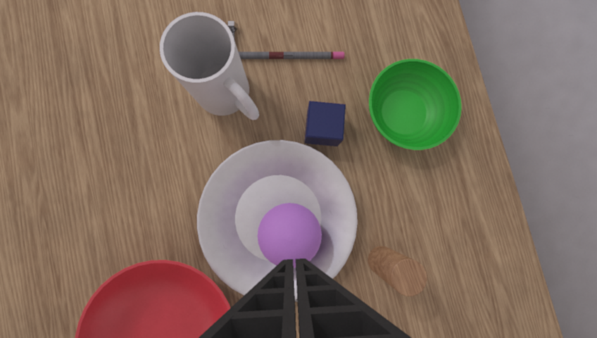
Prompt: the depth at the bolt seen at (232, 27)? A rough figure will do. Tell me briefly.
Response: 0.36 m.

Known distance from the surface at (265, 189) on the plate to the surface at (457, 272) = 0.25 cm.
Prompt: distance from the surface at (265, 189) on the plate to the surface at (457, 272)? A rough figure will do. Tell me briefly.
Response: It looks closer to 0.25 m, so I'd double-check that 0.25 cm.

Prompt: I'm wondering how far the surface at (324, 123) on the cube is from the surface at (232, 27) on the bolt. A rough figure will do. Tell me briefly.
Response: Roughly 0.17 m.

